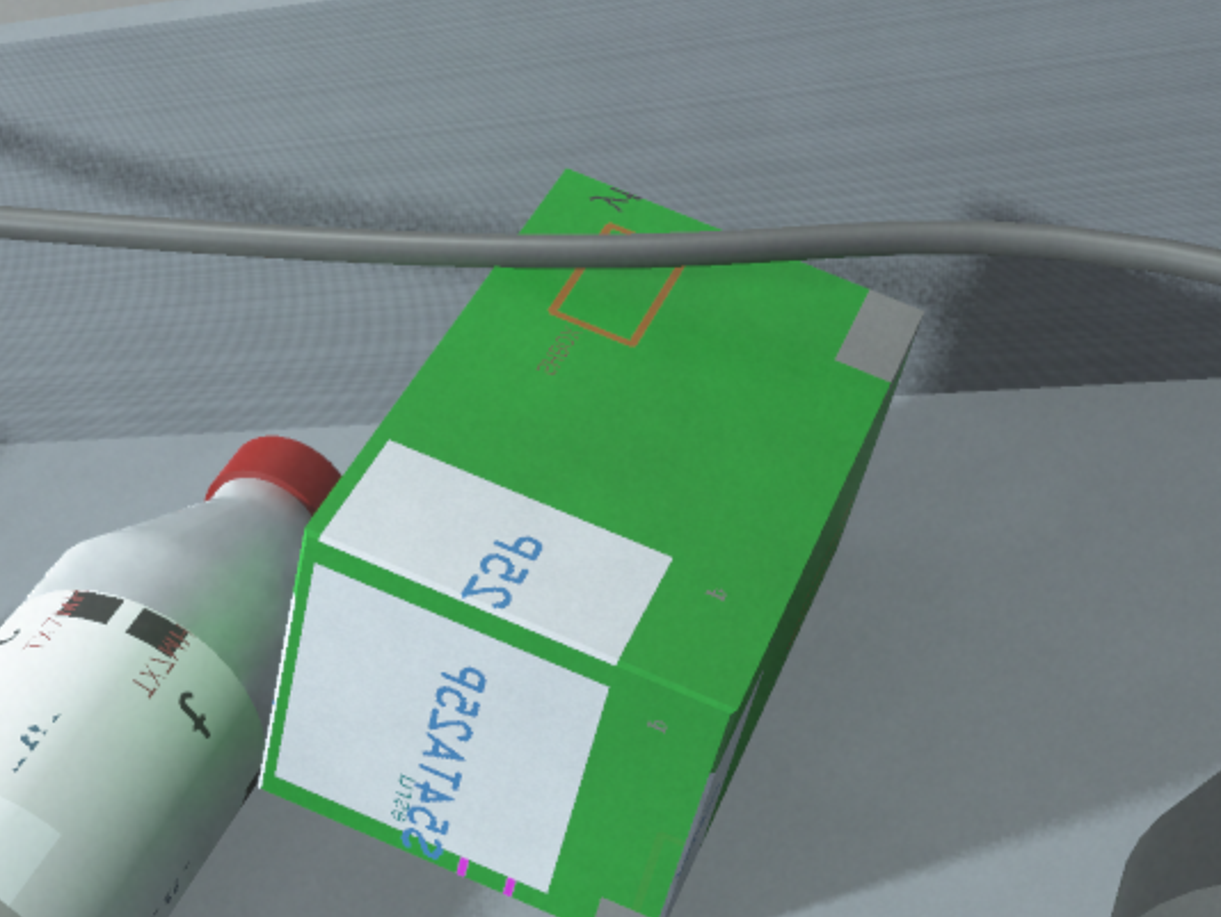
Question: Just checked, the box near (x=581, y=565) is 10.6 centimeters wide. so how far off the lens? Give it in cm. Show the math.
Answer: Physical size = 10.6 cm (given)
Edges: (361, 450), (794, 637)
Size in the image = √((794 - 361)² + (637 - 450)²) = 472 px
Focal length ≈ 2560 px
Depth = focal length × physical size / size in the image = 2560 × 10.6 / 472 = 57.5 cm
